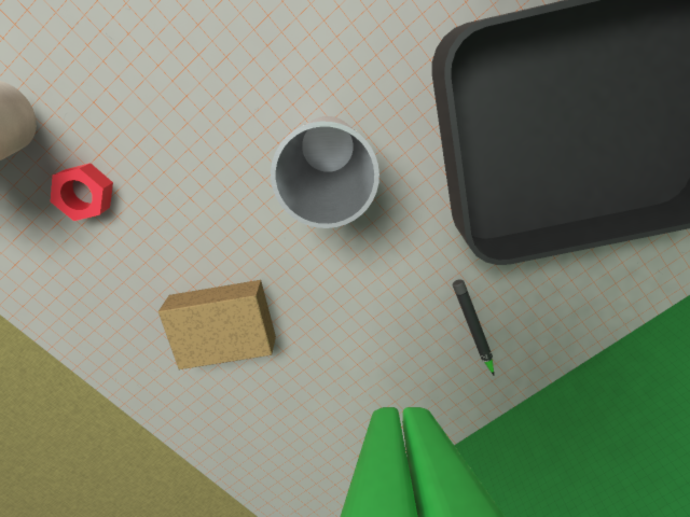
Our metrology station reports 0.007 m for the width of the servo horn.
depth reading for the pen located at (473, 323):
0.465 m
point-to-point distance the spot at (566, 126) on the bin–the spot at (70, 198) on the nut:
0.401 m
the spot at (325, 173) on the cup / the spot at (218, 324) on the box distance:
0.156 m
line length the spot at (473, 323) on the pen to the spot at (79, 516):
1.714 m
